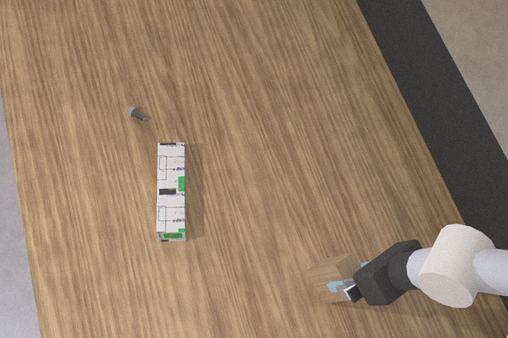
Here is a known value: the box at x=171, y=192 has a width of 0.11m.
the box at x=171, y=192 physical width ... 0.11m
